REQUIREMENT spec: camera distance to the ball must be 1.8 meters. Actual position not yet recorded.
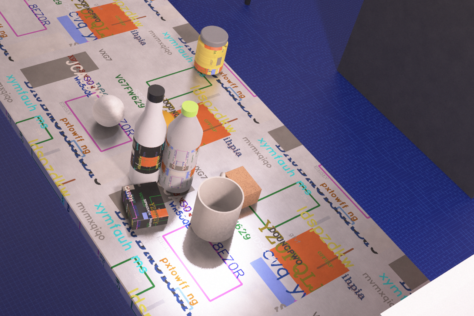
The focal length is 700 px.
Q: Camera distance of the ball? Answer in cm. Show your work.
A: Actual size ≈ 6.5 cm
Edges: (92, 110), (124, 110)
Size in the image = 124 − 92 = 32 px
Distance = focal length × actual size / size in the image = 700 × 6.5 / 32 = 142.2 cm
